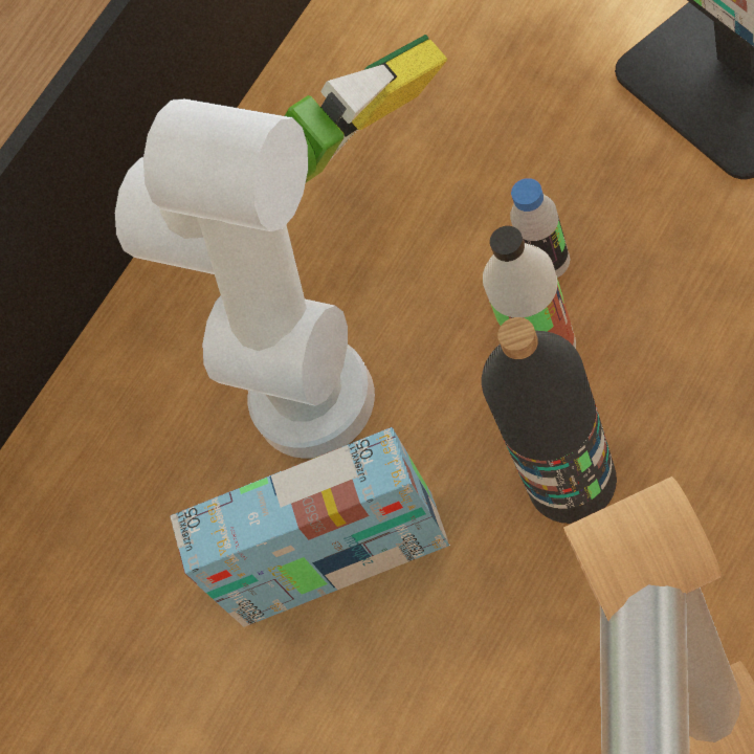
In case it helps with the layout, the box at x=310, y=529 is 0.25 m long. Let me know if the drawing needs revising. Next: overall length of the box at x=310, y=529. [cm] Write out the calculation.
Real size = 25.0 cm (from the question)
So the length is 25.0 cm.
